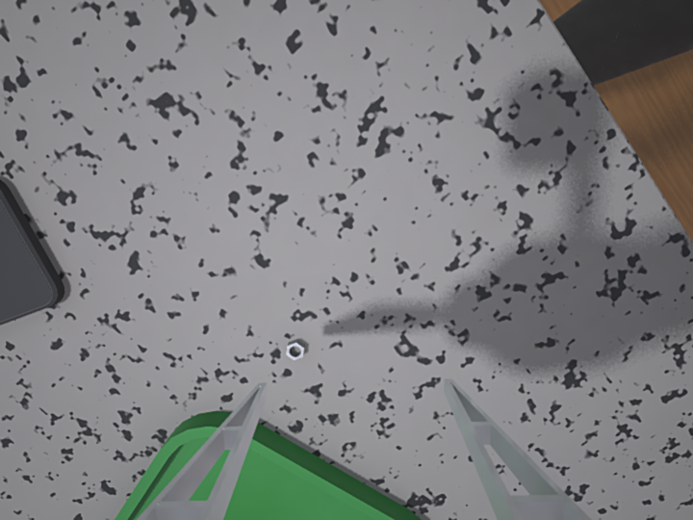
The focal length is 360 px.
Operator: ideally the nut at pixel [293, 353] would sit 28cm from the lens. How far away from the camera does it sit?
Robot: 20.7cm
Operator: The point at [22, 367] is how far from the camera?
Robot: 21.4cm
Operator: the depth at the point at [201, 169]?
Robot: 18.5cm
